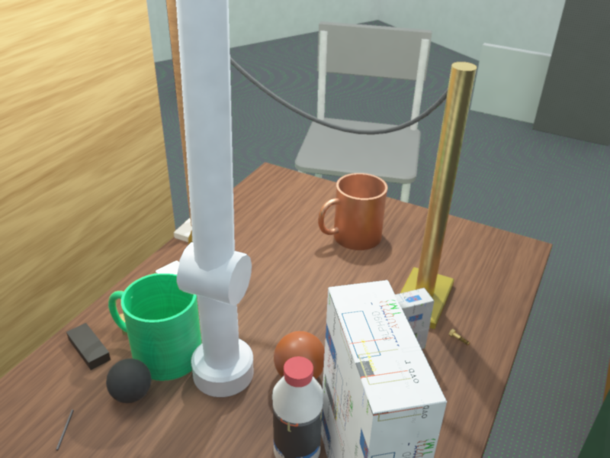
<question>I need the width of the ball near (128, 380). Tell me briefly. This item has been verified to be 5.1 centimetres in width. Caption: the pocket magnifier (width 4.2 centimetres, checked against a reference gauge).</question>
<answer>5.1 centimetres</answer>
